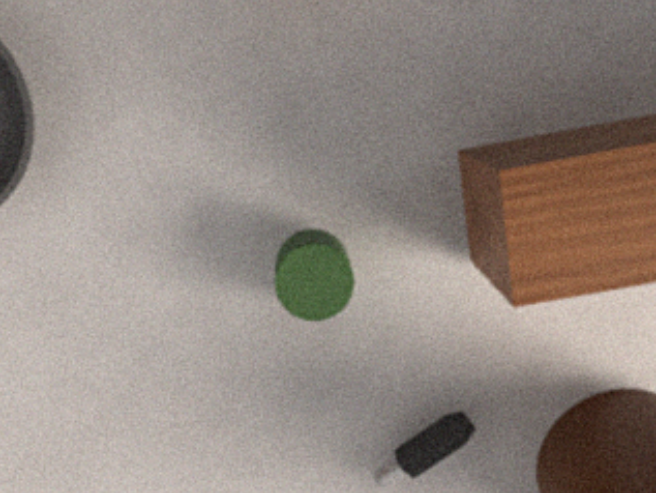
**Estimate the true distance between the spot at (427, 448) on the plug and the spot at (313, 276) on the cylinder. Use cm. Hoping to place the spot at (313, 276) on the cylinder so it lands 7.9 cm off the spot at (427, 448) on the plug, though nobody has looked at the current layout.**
9.3

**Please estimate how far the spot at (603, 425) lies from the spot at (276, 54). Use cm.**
19.3

